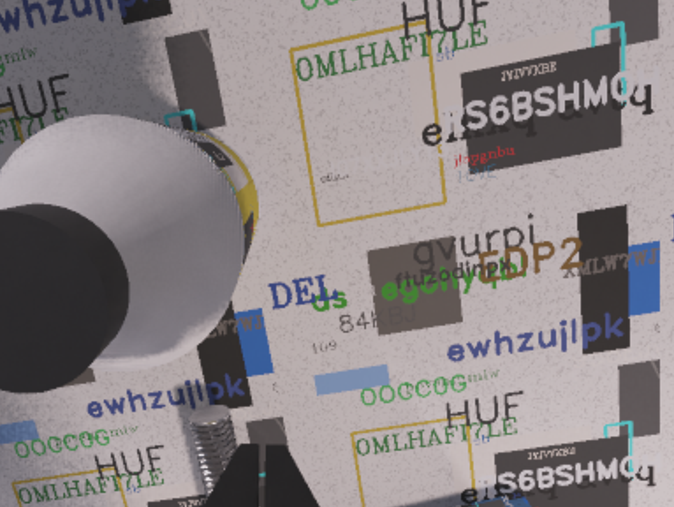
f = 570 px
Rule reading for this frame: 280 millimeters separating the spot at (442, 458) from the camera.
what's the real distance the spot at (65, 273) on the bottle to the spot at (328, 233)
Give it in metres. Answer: roughly 0.178m
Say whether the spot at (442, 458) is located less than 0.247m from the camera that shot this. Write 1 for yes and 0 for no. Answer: 0
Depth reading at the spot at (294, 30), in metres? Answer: roughly 0.24m
